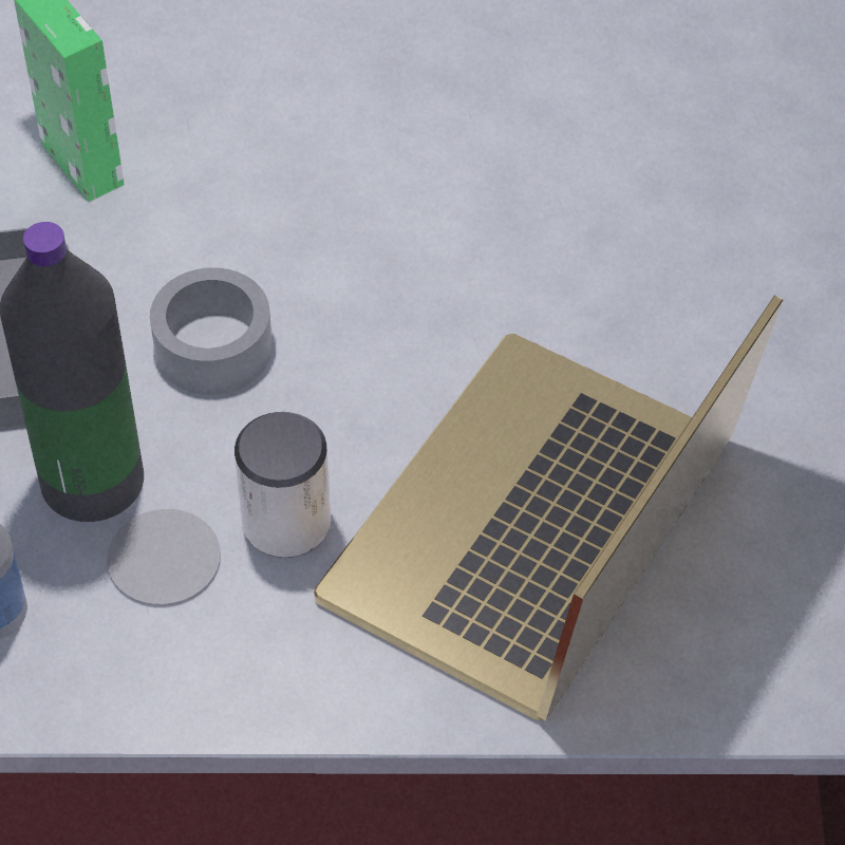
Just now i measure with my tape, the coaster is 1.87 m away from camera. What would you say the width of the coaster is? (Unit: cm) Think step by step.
Depth ≈ 187.0 cm (your figure)
Edge pixels: (107, 557), (220, 557)
Size in pixels = 220 - 107 = 113 px
Focal length ≈ 2270 px
Actual size = depth · size in pixels / focal length = 187.0 · 113 / 2270 = 9.3 cm
